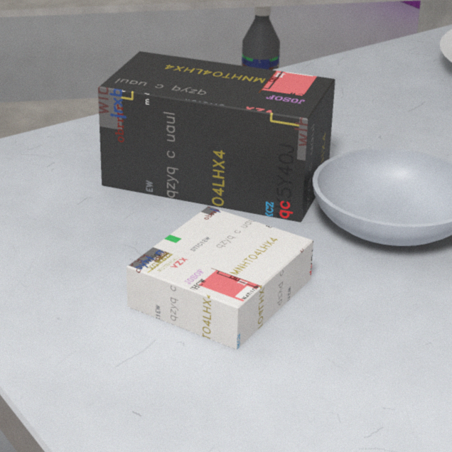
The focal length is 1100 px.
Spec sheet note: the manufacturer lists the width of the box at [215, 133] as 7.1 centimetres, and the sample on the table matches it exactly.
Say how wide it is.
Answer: 7.1 centimetres.
